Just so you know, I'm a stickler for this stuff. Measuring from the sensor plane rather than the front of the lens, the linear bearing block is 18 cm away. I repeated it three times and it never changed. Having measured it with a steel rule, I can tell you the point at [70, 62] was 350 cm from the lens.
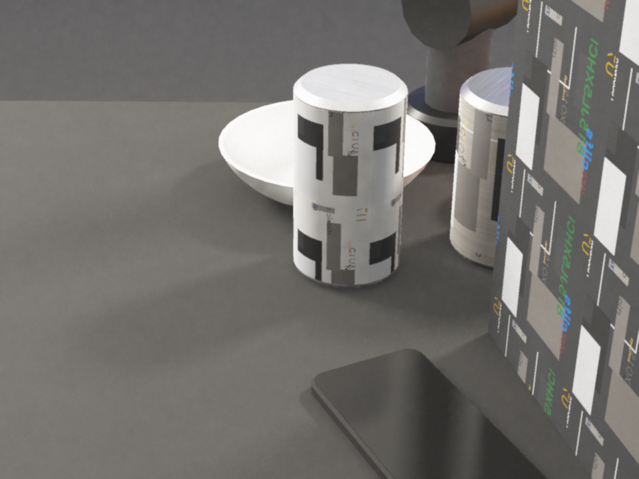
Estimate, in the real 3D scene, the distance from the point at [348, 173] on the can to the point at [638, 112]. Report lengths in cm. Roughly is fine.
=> 27 cm
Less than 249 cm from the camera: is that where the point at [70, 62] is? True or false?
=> False
